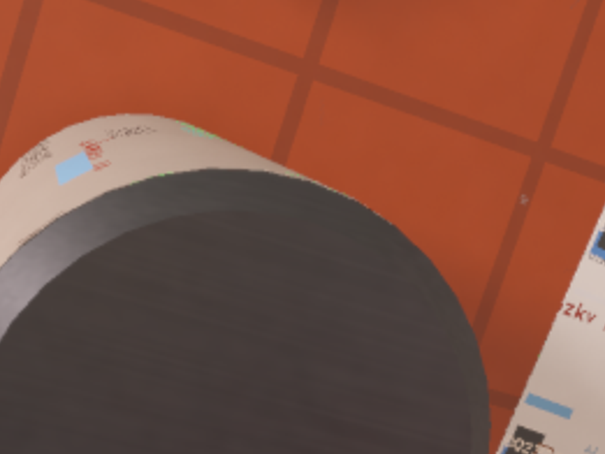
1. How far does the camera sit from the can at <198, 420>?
128 mm
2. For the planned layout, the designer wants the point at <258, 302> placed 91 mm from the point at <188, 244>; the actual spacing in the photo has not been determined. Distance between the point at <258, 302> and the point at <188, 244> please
10 mm
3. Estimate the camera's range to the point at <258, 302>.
127 mm
